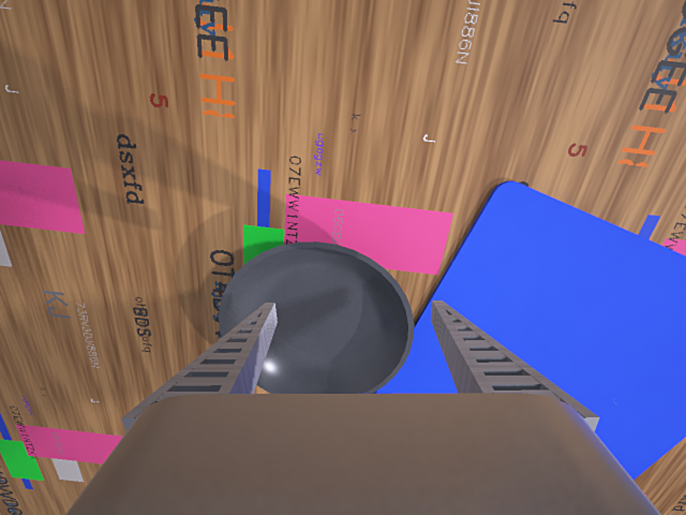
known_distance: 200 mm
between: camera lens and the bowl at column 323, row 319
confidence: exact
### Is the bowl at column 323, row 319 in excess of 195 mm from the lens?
yep

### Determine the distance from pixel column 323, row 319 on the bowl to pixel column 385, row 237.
65 mm

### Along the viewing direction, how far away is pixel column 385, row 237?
182 mm

